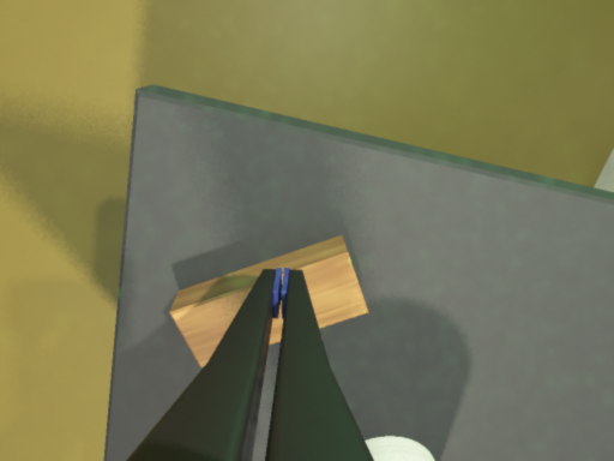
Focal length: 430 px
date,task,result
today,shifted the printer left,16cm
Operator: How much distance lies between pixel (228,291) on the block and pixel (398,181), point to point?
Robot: 8.6cm
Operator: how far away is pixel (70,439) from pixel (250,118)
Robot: 124cm
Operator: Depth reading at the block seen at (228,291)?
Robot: 18.1cm
